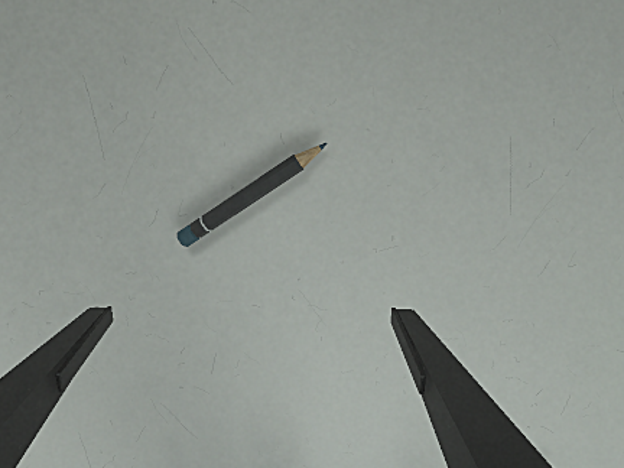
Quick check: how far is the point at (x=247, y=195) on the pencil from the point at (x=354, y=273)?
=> 7.5 centimetres
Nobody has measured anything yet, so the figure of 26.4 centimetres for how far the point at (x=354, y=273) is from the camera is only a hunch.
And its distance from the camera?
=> 24.5 centimetres
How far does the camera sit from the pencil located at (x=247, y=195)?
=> 21.7 centimetres
